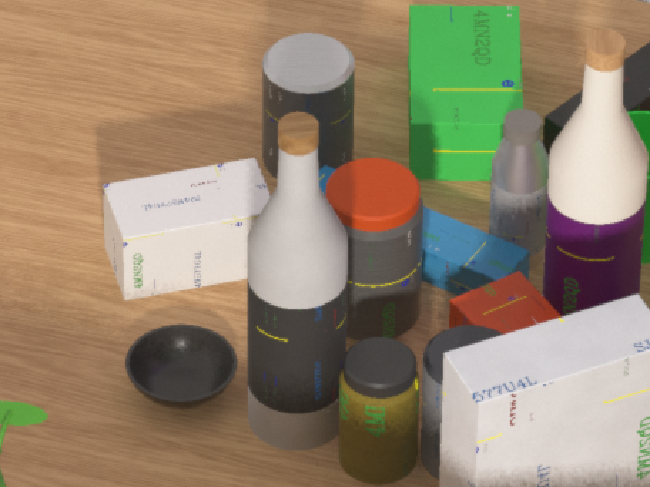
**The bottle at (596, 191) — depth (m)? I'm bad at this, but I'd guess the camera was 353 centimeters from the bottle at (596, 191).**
4.01 meters

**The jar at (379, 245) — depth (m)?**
4.08 meters

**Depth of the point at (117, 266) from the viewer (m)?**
4.19 meters

